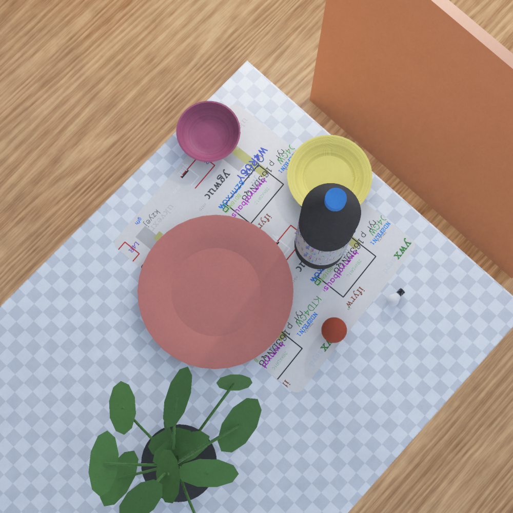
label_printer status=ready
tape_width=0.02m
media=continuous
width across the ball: 0.04m
